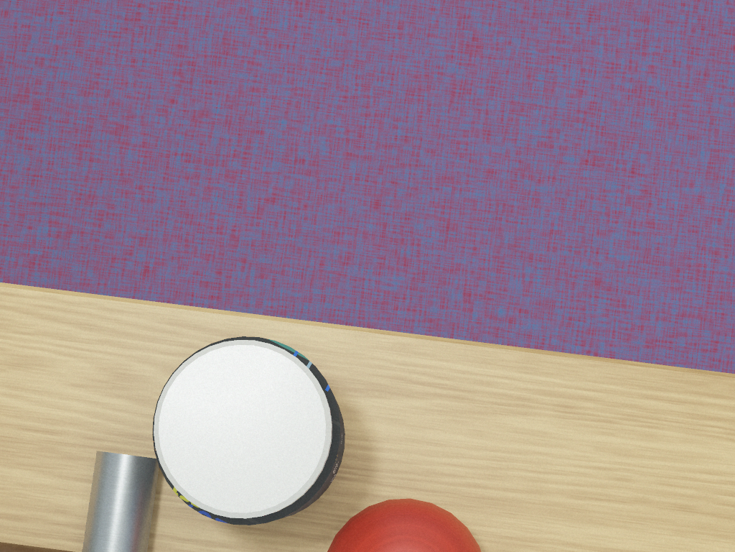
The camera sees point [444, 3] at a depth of 139.8cm.
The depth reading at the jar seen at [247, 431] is 63.1cm.
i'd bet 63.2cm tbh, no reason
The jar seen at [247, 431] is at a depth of 63.1cm.
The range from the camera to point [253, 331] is 75.6cm.
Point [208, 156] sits 138.4cm from the camera.
